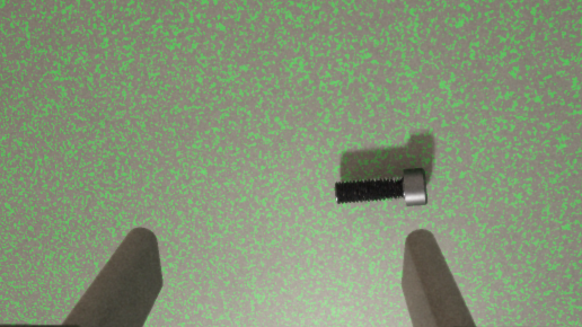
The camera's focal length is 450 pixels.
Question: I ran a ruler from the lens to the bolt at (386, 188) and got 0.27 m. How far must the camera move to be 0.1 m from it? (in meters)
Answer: 0.17 m.

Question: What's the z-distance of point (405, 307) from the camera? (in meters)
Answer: 0.305 m.

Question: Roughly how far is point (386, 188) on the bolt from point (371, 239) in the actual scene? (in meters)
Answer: 0.045 m.

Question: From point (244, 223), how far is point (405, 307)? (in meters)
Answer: 0.124 m.

